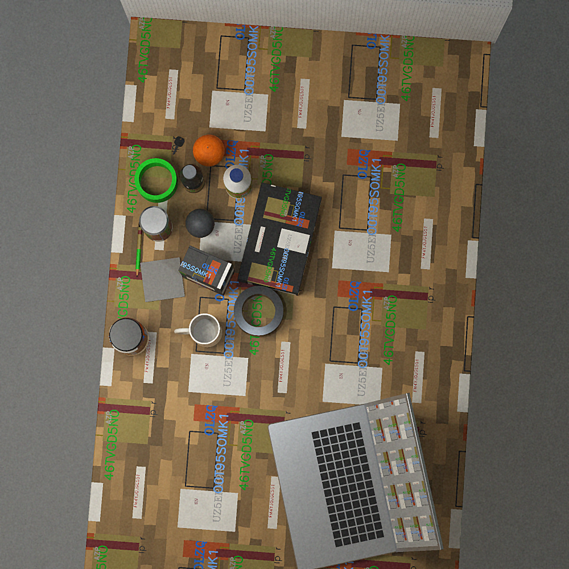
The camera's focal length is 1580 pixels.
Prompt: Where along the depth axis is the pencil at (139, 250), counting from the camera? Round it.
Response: 3.6 m

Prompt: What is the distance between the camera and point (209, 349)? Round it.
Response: 3.6 m

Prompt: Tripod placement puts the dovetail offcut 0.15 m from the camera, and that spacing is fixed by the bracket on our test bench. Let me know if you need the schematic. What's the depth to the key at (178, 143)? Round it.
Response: 3.7 m

